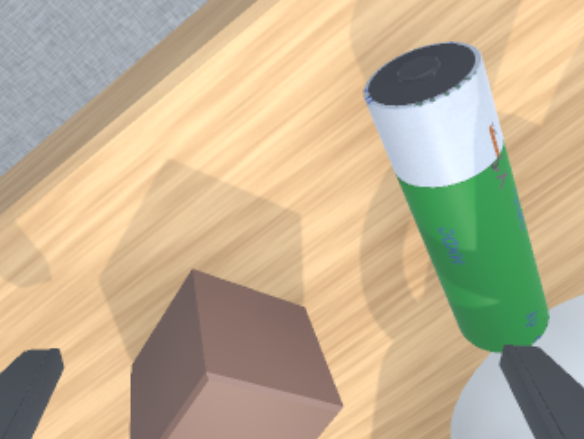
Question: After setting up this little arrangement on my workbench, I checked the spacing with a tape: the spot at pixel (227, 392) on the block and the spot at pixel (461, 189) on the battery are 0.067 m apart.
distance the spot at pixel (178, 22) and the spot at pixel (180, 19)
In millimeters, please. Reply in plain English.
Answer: 7 millimeters

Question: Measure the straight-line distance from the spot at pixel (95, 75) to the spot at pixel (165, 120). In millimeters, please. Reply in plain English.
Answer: I get 826 millimeters.

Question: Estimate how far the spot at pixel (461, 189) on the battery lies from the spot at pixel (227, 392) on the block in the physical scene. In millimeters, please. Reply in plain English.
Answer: 67 millimeters, as you mentioned.

